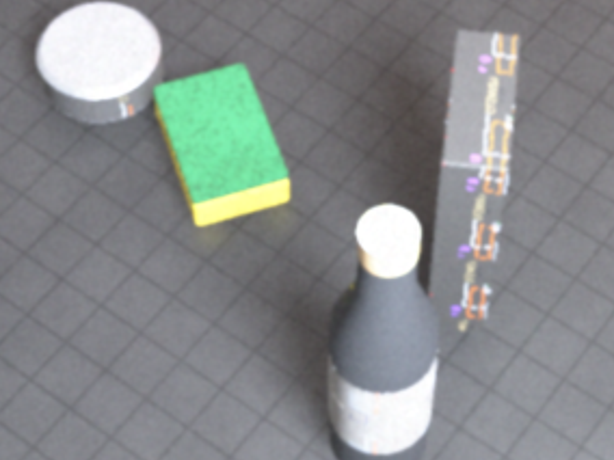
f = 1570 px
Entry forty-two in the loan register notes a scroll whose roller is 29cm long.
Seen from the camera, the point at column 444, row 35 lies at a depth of 113cm.
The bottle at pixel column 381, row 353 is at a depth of 82cm.
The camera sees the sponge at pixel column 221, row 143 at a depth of 104cm.
